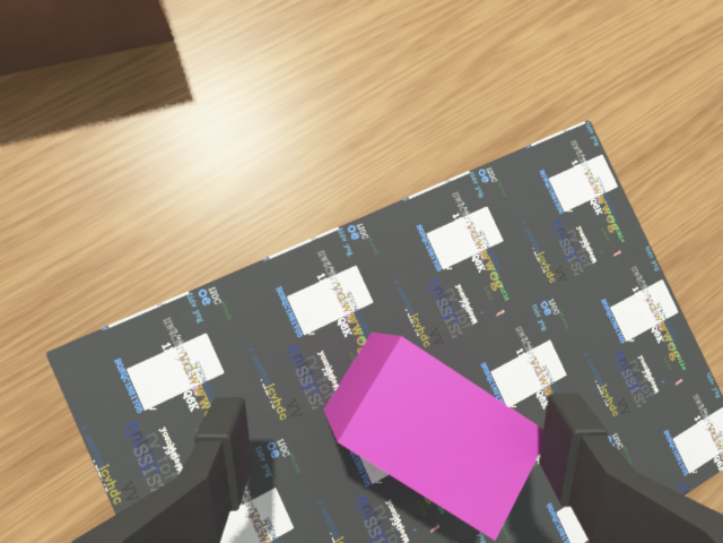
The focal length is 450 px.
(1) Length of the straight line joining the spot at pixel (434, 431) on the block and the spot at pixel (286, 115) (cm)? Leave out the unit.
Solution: 15.2
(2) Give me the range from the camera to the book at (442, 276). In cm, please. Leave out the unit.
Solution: 19.2
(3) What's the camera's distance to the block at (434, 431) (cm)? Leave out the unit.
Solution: 13.5
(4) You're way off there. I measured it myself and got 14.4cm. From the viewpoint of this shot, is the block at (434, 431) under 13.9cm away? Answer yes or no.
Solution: No
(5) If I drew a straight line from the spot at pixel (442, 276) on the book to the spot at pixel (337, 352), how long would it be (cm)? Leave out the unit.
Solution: 5.8
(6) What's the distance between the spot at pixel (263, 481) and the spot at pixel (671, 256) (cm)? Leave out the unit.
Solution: 24.1
